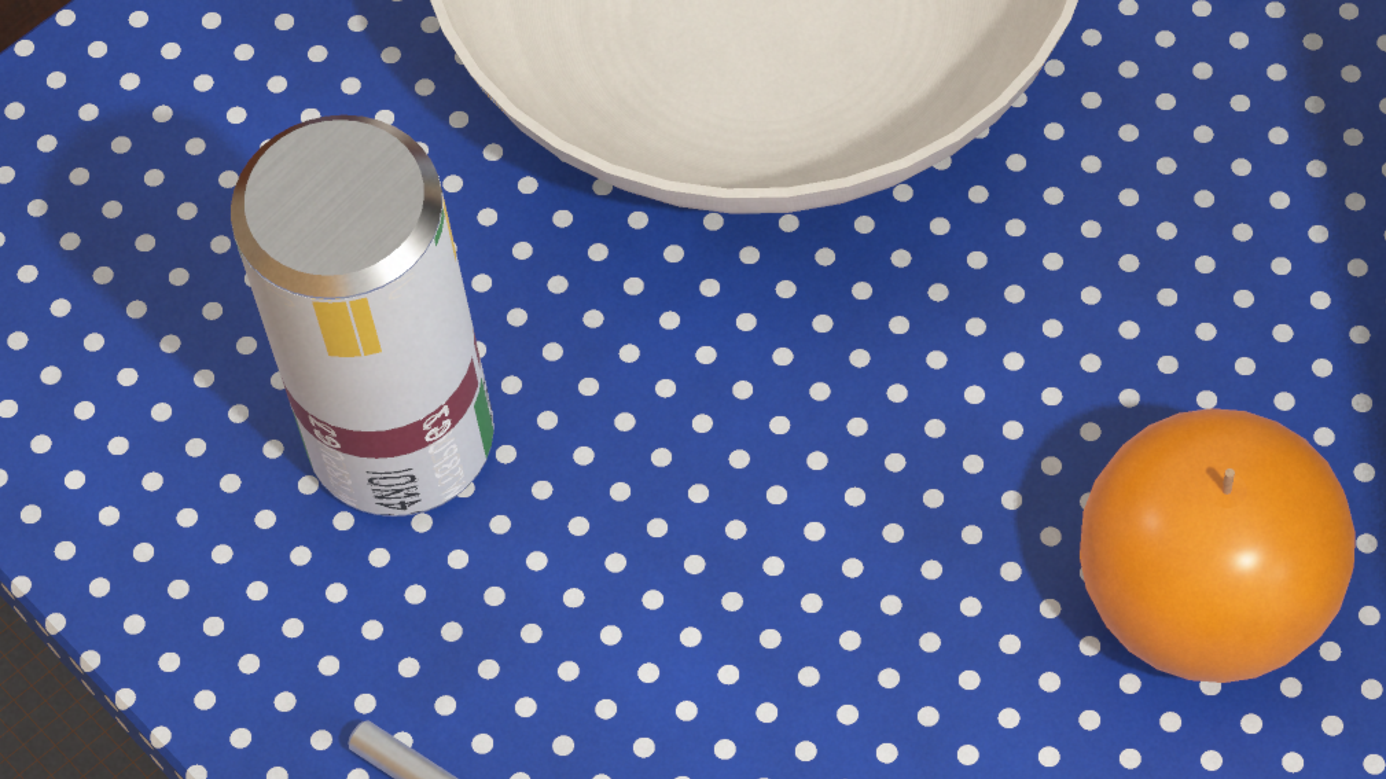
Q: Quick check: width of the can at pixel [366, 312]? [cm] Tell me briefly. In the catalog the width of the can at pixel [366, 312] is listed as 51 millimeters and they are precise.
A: 5.1 centimeters, as you mentioned.
